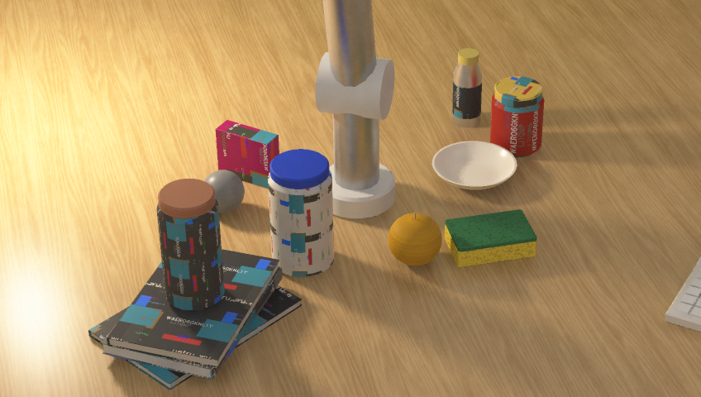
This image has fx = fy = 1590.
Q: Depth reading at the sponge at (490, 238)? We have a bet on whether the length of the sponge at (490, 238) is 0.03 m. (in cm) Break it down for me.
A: Actual size ≈ 11.3 cm
Edge pixels: (447, 244), (533, 232)
Size in pixels = √((533 - 447)² + (244 - 232)²) = 87 px
Distance = focal length × actual size / size in pixels = 1590 × 11.3 / 87 = 206.5 cm
